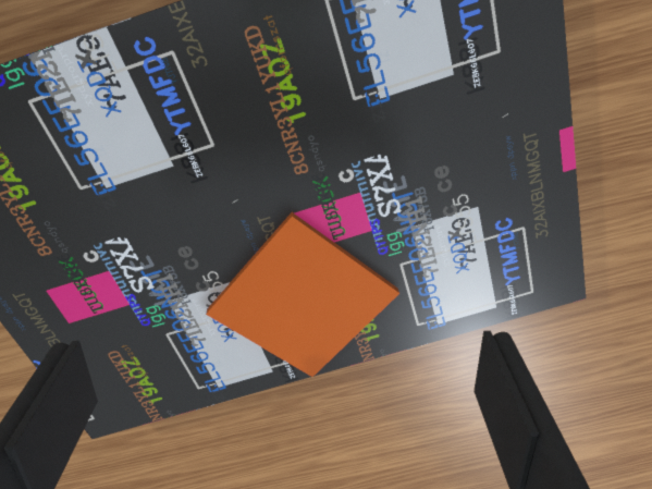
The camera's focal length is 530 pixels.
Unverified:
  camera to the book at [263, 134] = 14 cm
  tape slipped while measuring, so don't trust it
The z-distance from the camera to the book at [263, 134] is 18 cm.
